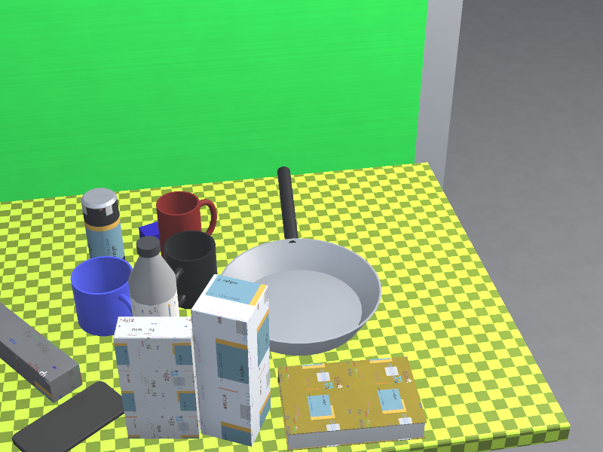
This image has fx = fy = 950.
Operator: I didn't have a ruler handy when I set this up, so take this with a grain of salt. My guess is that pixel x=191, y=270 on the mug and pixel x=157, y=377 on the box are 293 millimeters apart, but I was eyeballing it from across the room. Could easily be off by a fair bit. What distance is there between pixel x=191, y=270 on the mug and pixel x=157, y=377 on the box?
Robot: 256 millimeters
